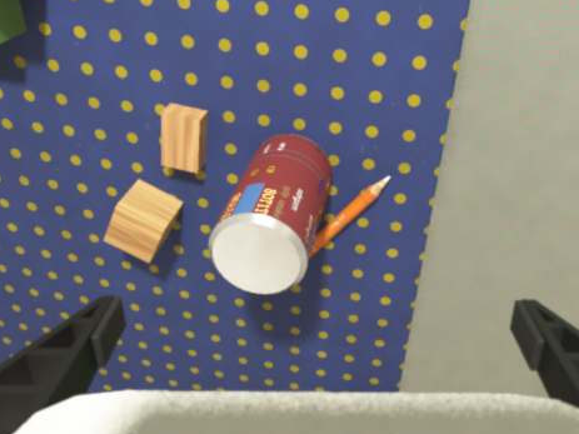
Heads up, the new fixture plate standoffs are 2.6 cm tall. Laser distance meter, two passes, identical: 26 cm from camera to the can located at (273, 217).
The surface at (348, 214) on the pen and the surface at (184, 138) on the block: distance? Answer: 11 cm
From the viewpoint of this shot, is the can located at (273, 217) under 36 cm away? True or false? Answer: True
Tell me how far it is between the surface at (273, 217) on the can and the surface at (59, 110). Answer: 18 cm
